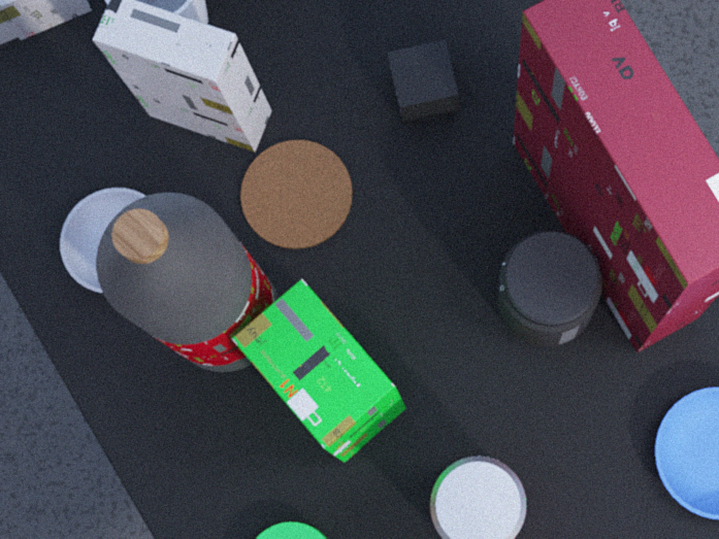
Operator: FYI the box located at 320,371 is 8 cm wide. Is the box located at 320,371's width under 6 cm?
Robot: No.
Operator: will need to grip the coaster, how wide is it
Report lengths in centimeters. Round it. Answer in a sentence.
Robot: In reality, the coaster is 12 cm wide.
